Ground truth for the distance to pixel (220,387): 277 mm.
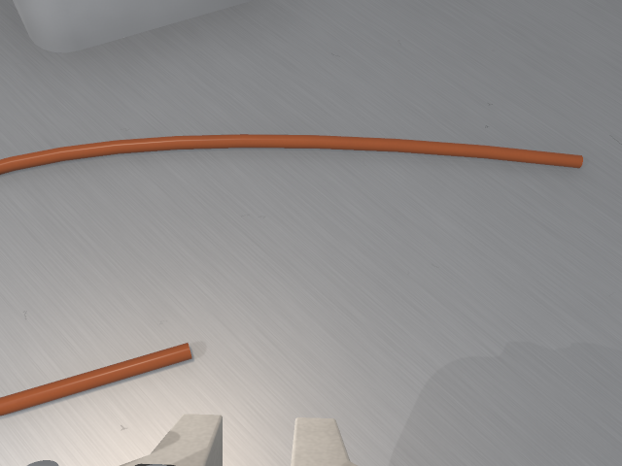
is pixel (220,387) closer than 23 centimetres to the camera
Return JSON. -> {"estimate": false}
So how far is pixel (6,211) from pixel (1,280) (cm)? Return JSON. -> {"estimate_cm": 4}
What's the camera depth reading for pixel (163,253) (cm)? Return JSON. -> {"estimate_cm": 31}
